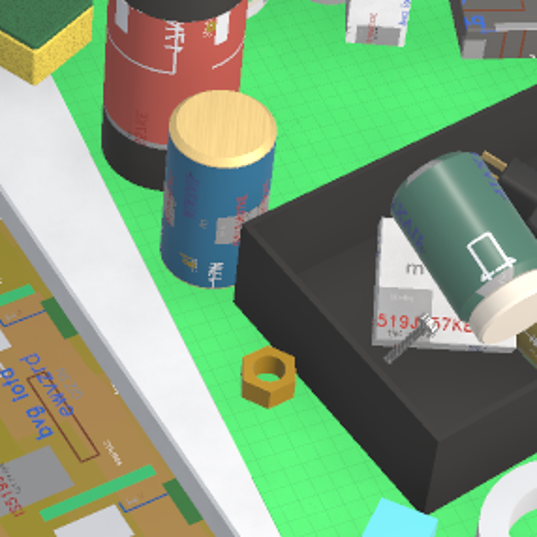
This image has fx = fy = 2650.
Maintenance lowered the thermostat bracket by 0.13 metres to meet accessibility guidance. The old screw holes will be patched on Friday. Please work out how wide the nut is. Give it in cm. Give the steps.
Distance from the camera ≈ 162.6 cm
Edges: (241, 377), (295, 377)
Size in the image = 295 - 241 = 54 px
True size = distance from the camera * size in the image / focal length = 162.6 * 54 / 2650 = 3.3 cm
